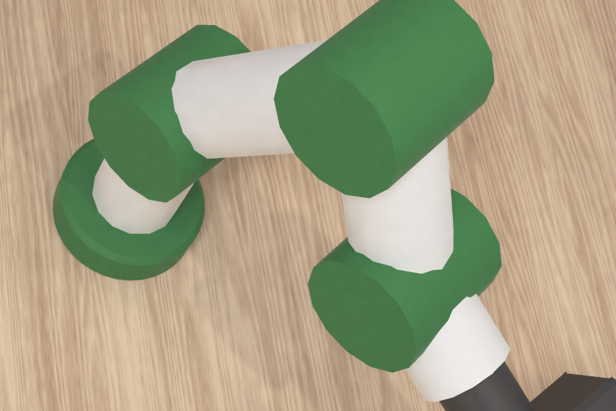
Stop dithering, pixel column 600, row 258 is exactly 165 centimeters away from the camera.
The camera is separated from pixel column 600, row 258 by 165 centimeters.
